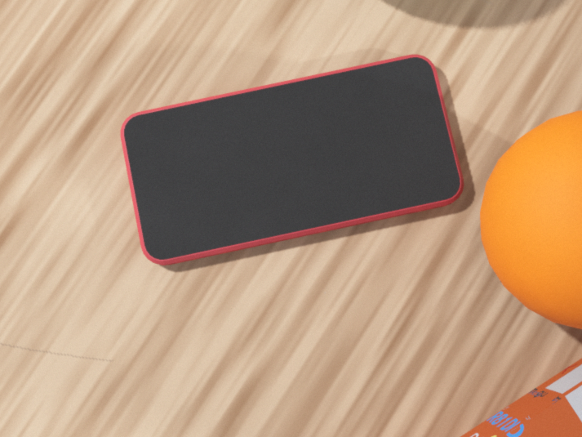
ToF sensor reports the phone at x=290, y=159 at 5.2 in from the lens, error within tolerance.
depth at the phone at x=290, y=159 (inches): 5.2
